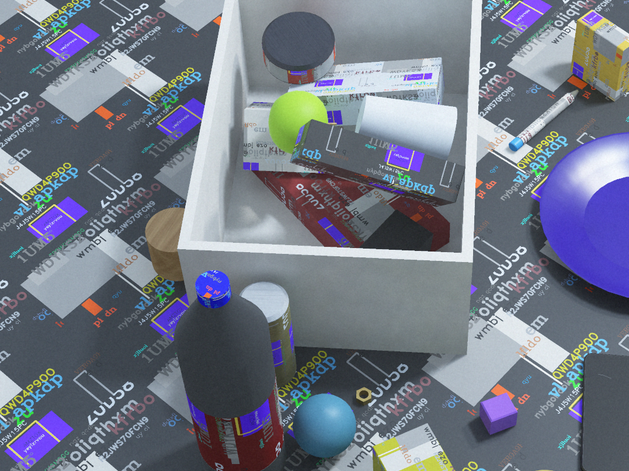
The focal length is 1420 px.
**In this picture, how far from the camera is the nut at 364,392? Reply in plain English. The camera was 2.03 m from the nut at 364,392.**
2.03 m, as you mentioned.

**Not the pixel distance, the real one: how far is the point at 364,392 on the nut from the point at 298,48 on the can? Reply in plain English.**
Straight line: 0.54 m.

